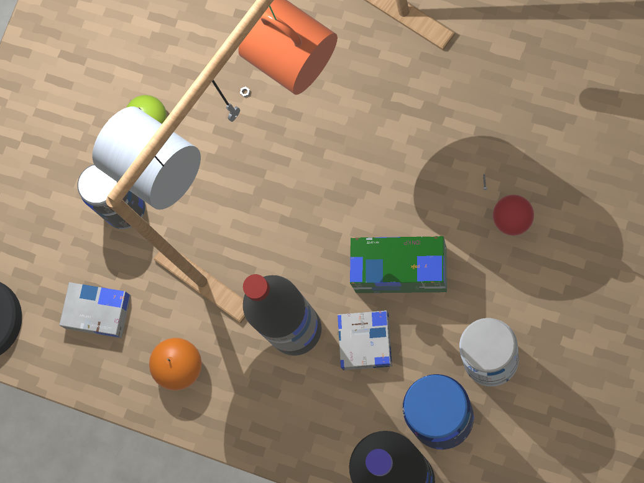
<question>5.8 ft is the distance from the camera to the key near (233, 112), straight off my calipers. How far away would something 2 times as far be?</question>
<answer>11.6 ft</answer>
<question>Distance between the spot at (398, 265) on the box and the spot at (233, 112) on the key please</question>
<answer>1.1 ft</answer>
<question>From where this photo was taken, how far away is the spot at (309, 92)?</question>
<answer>6.9 ft</answer>
